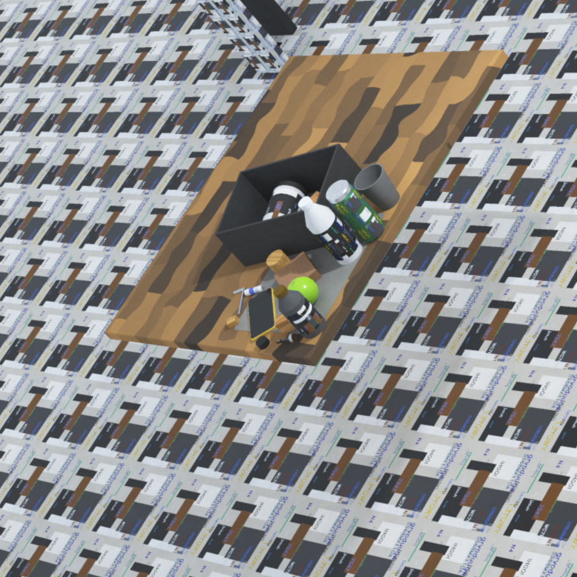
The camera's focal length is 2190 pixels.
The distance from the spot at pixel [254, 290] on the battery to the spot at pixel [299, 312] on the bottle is 0.31 m.
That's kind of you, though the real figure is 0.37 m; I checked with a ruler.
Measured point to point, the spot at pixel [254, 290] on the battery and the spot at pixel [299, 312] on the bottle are 0.37 m apart.
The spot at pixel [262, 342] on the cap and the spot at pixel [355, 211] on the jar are 0.43 m apart.
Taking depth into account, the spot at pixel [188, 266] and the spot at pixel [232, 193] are 0.3 m apart.
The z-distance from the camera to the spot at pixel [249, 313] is 6.04 m.
